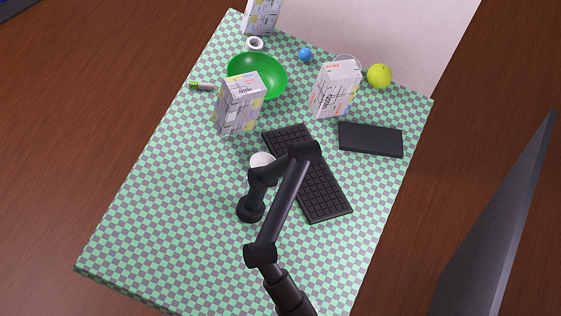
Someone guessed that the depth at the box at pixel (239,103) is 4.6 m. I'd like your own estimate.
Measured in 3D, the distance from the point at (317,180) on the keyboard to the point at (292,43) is 0.5 m.
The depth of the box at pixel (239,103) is 3 m.
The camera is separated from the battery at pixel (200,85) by 3.2 m.
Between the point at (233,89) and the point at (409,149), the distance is 0.6 m.
